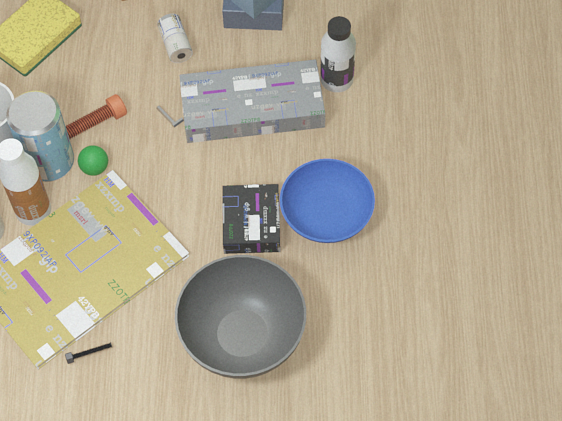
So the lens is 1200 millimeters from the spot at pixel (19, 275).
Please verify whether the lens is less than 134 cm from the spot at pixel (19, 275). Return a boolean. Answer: true
